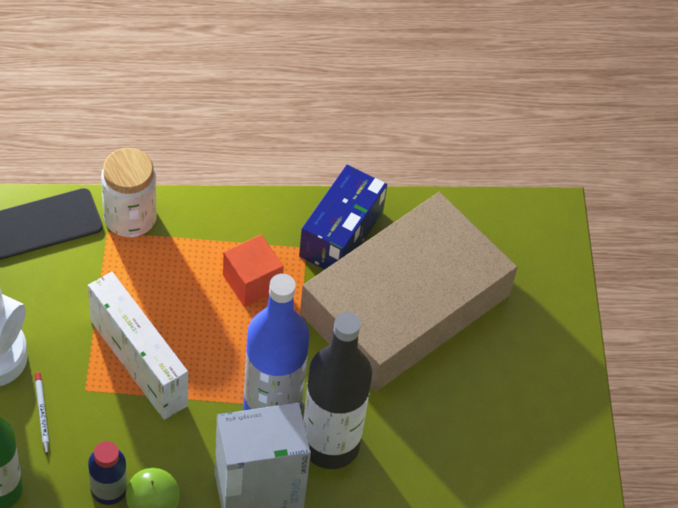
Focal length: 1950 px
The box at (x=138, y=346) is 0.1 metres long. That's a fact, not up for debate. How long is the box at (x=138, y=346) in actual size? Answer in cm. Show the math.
Actual size ~ 10.0 cm (your figure)
No estimate is needed, so the answer is 10.0 cm.
